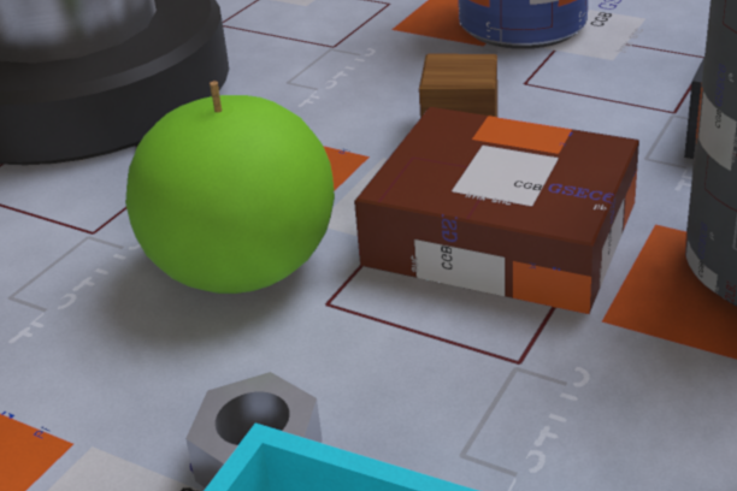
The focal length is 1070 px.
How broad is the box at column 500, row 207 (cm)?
The box at column 500, row 207: about 9 cm.
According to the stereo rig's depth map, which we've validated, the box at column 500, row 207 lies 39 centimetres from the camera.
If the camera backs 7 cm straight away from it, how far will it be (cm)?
It works out to 46 cm.
